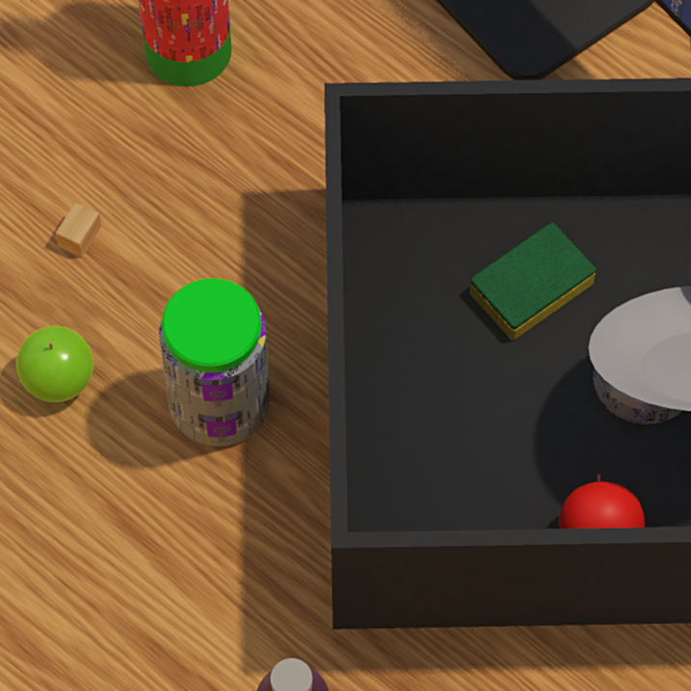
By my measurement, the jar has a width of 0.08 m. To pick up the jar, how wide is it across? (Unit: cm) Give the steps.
Actual size = 8.0 cm, as given
So the width is 8.0 cm.
